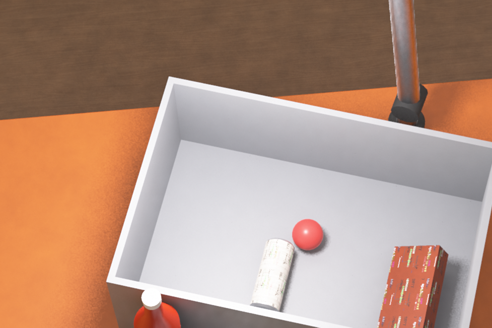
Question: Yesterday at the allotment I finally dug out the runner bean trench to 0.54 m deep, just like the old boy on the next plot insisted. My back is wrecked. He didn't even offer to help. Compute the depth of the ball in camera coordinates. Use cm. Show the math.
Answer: Physical size ≈ 5.5 cm
Edges: (292, 234), (323, 234)
Size in the image = 323 - 292 = 31 px
Focal length ≈ 1570 px
Depth = focal length * physical size / size in the image = 1570 * 5.5 / 31 = 278.5 cm
